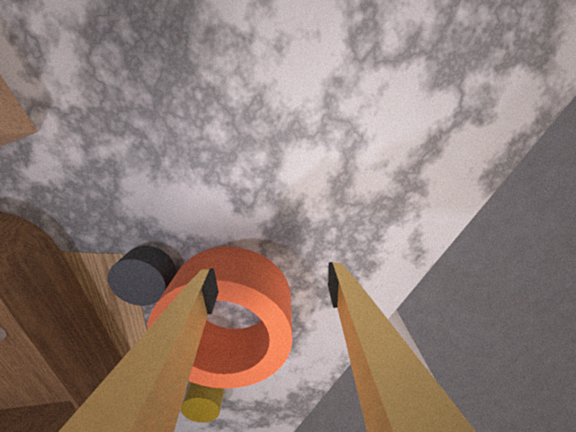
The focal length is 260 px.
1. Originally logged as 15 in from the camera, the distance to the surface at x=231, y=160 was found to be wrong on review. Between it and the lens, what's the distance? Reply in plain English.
Depth: 7.7 in.
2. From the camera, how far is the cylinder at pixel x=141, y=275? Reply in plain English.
I'd estimate 8.1 in.
